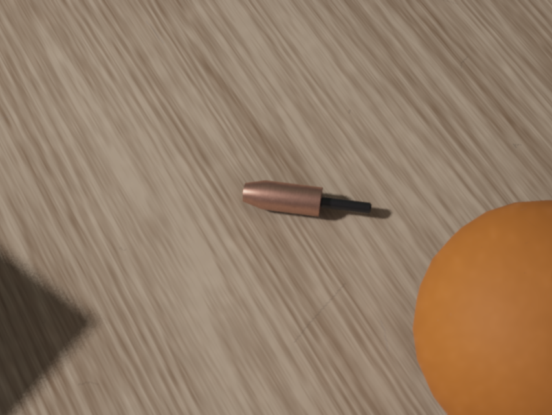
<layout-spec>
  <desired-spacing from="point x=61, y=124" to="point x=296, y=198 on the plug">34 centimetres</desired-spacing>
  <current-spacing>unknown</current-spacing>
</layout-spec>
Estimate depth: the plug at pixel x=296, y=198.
about 35.5 centimetres

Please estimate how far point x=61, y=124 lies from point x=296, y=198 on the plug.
about 9.8 centimetres

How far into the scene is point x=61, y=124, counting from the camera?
about 38.4 centimetres

